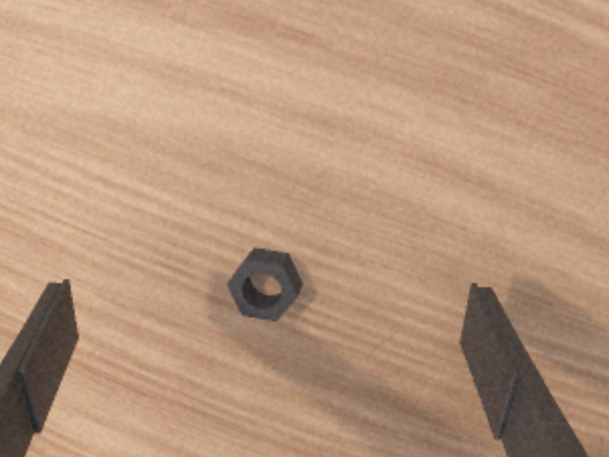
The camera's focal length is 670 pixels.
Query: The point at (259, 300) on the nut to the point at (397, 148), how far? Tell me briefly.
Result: Just about 5.3 cm.
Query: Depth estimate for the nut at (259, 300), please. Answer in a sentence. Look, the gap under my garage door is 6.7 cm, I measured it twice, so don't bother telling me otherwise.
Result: The camera is 17.5 cm from the nut at (259, 300).
